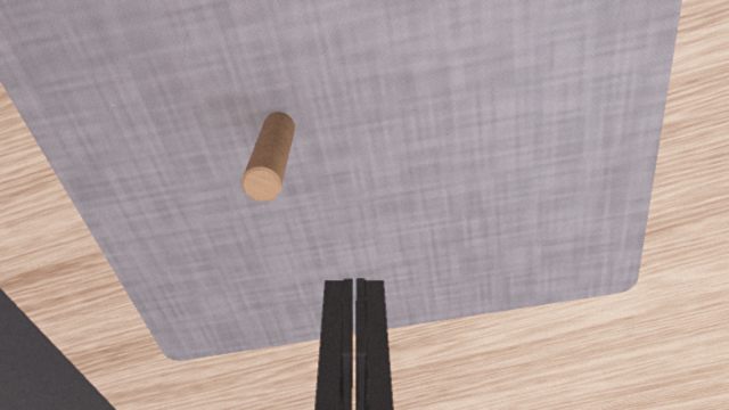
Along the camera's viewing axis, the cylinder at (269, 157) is 0.242 m out.
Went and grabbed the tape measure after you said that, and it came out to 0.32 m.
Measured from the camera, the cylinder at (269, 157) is 0.32 m away.
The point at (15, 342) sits 2.143 m from the camera.
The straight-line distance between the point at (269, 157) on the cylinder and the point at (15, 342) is 2.452 m.
